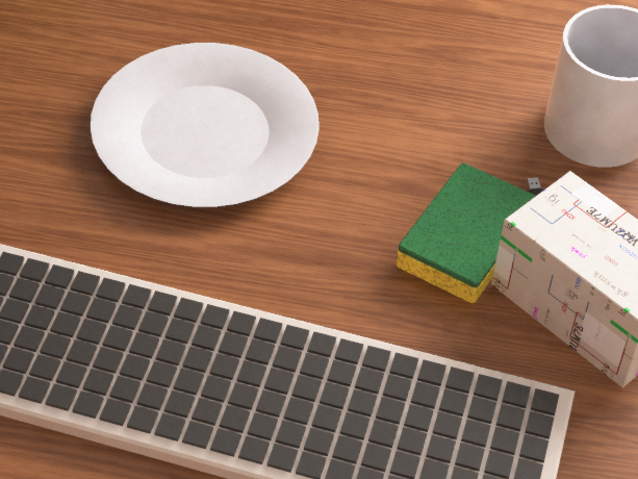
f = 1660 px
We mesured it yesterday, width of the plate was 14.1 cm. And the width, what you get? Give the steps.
Physical size = 14.1 cm (given)
So the width is 14.1 cm.
